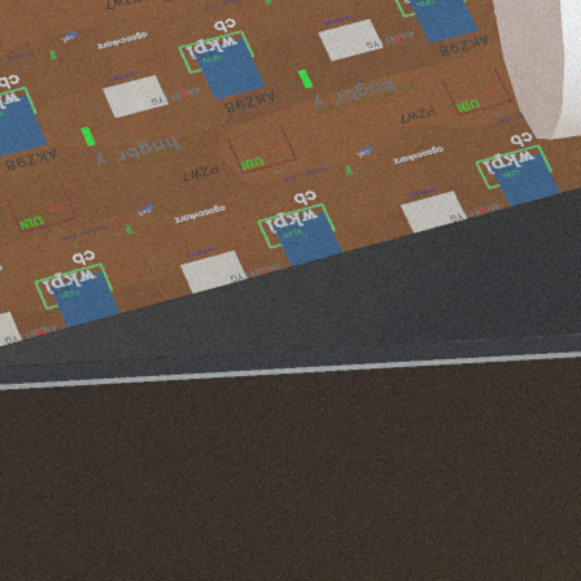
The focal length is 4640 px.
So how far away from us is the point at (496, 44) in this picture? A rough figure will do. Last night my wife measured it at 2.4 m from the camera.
That's given as 2.4 m.

